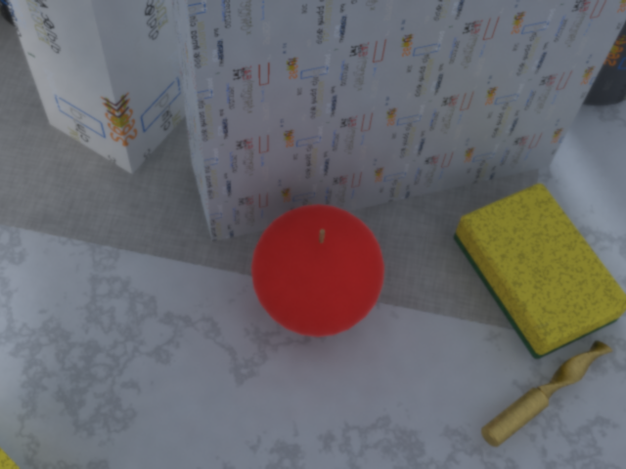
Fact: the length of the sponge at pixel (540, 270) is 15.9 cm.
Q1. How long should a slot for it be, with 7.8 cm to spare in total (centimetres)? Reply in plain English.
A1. That would be 23.7 cm.

